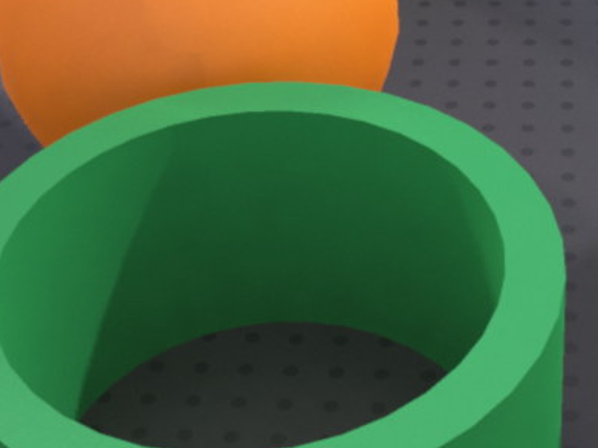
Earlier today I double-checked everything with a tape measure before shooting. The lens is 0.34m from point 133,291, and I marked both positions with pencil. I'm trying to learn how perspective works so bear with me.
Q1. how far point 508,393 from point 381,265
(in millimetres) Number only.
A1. 86

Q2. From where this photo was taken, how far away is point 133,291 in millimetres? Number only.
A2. 340

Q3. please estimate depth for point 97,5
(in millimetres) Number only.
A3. 335

